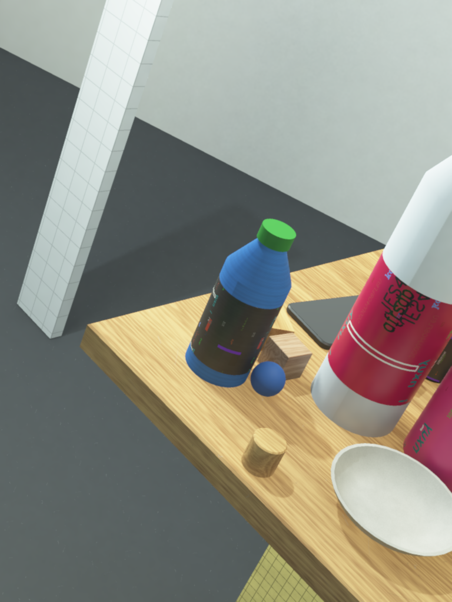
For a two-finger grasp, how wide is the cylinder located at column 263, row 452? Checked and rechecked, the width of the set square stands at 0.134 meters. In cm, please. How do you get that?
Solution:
Distance ≈ 70.5 cm
Endpoints: (247, 444), (279, 461)
Span in pixels = √((279 − 247)² + (461 − 444)²) = 36 px
Focal length ≈ 890 px
Actual span = distance × span in pixels / focal length = 70.5 × 36 / 890 = 2.9 cm
